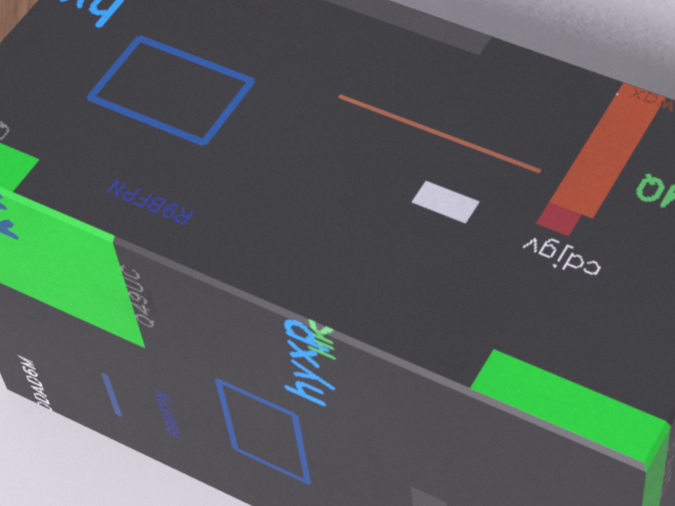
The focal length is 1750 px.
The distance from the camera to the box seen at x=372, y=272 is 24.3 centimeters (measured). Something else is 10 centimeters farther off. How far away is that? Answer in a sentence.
That would be 34.3 centimeters.

